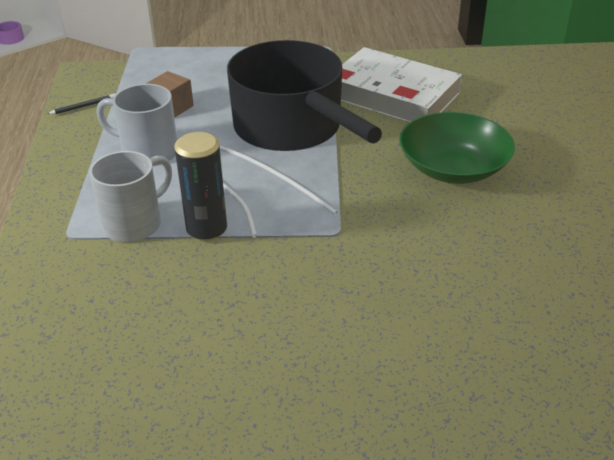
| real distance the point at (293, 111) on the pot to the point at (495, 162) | 0.295 m |
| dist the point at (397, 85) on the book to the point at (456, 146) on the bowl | 0.152 m |
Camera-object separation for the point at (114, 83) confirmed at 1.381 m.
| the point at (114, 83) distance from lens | 1.381 m |
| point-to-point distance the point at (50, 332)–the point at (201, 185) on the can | 0.244 m |
